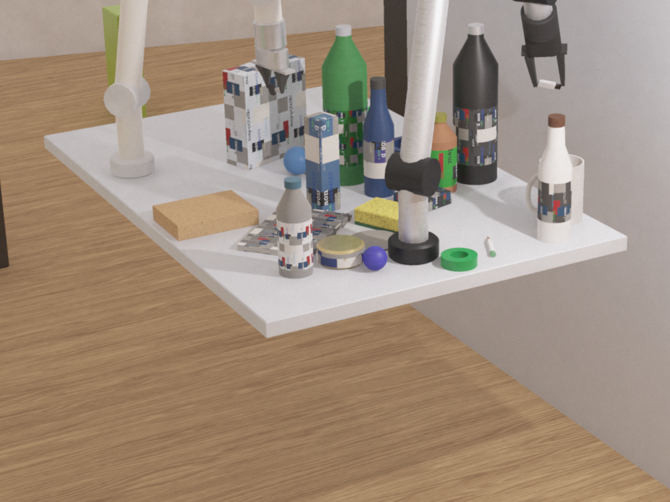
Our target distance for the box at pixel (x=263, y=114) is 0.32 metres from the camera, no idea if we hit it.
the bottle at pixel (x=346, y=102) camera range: 3.33 metres
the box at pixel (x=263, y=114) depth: 3.48 metres
